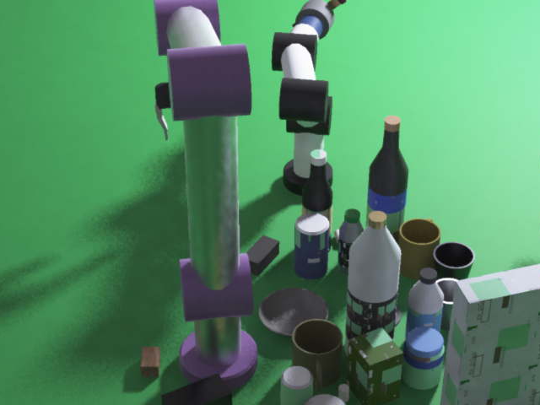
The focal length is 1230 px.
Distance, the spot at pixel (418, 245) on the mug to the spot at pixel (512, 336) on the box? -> 0.39 m
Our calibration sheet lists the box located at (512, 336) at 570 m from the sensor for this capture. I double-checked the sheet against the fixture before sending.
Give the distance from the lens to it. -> It looks closer to 2 m, so I'd double-check that 570 m.
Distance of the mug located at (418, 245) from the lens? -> 2.35 m
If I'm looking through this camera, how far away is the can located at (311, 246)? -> 2.34 m
